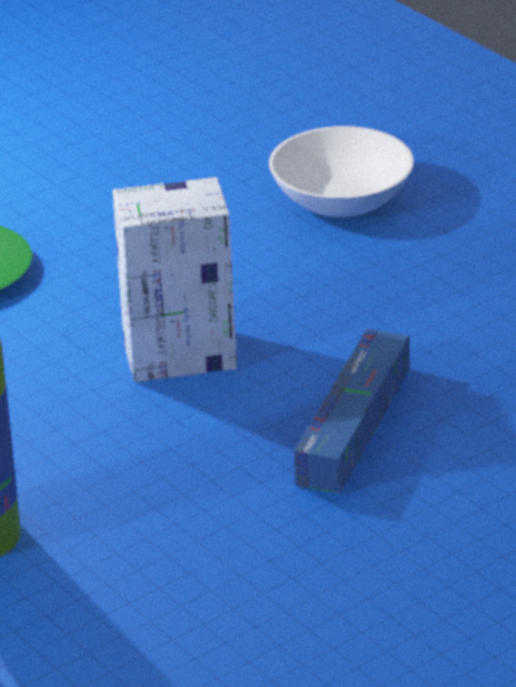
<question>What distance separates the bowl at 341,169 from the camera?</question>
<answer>About 273 centimetres.</answer>
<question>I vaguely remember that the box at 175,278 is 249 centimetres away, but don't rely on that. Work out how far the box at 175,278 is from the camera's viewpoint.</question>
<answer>About 239 centimetres.</answer>
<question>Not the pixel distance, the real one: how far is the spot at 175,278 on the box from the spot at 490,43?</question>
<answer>About 234 centimetres.</answer>
